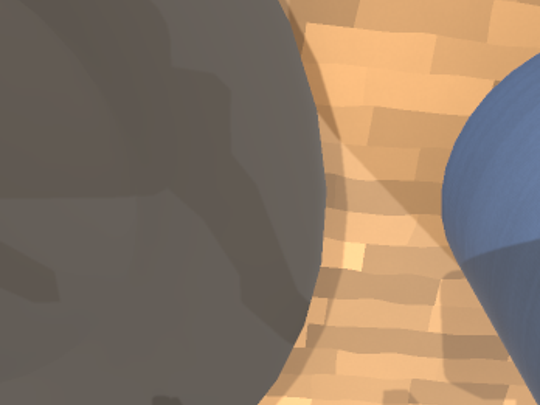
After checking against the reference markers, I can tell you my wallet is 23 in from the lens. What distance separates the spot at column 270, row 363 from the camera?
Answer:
Approx. 6.2 in
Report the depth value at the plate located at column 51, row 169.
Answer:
Approx. 5.8 in
